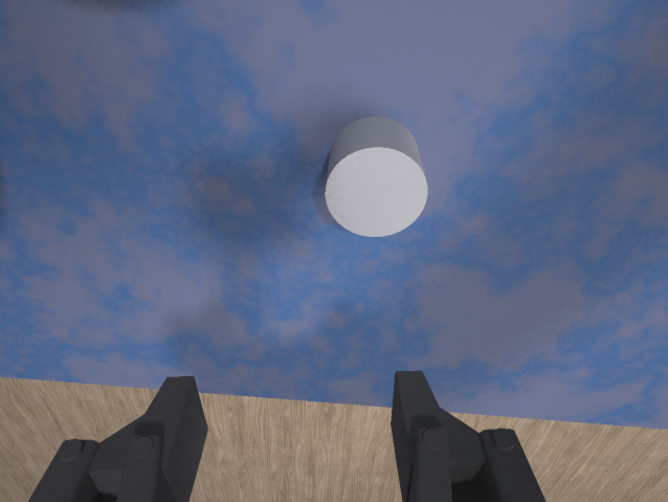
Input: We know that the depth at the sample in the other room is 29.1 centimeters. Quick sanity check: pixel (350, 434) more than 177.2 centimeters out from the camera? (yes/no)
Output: No
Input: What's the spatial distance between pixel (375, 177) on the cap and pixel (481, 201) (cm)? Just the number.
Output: 5.7
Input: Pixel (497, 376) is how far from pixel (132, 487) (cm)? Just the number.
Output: 20.4
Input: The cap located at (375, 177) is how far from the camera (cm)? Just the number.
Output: 14.2
